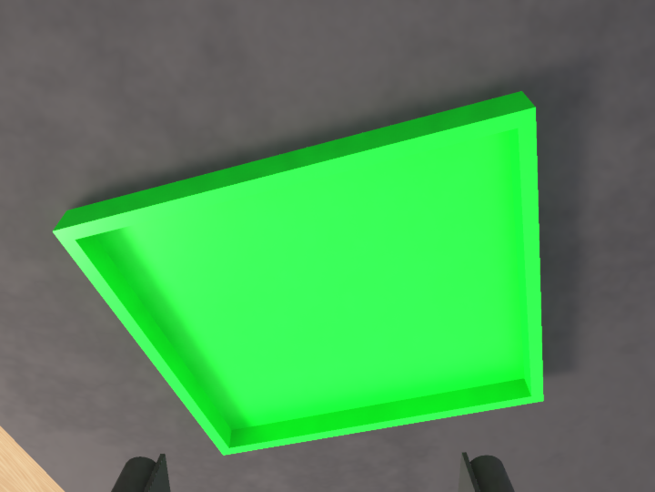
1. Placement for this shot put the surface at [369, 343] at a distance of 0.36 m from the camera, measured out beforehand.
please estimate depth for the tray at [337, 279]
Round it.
0.32 m
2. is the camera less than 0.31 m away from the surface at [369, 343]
No
